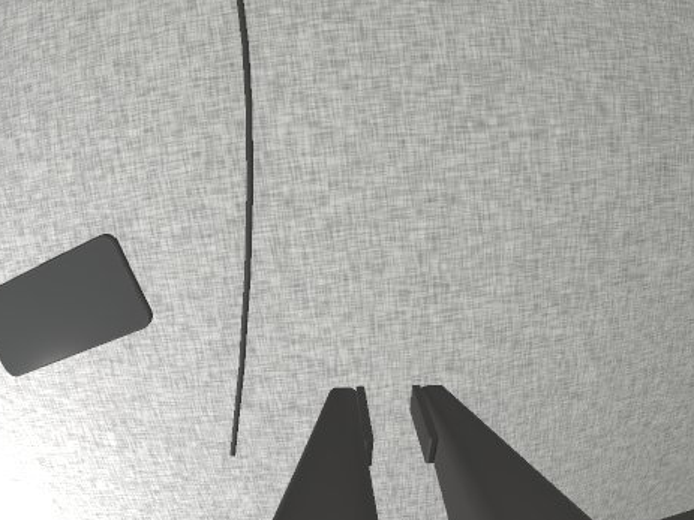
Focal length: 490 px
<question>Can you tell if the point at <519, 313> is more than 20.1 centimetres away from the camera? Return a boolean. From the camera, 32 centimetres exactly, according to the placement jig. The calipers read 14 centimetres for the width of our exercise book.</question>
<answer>true</answer>
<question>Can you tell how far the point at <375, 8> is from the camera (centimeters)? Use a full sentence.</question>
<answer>Seen from the camera, the point at <375, 8> lies at a depth of 26.3 centimetres.</answer>
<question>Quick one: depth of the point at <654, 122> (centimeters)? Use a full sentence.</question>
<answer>The scene depth at the point at <654, 122> is 29 centimetres.</answer>
